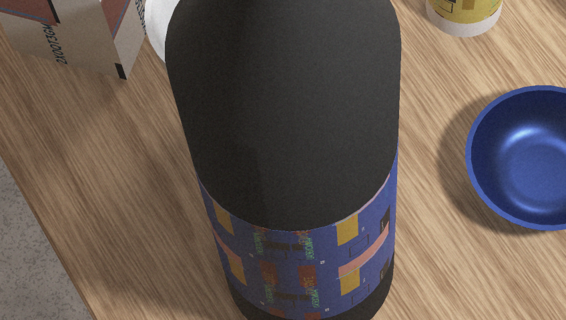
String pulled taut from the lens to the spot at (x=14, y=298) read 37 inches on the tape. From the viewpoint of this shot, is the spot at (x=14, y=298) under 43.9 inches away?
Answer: Yes.
